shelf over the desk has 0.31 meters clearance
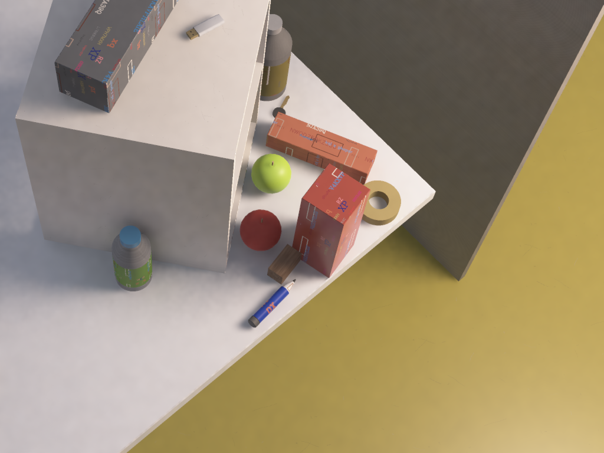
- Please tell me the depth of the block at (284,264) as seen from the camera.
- The block at (284,264) sits about 1.86 meters away.
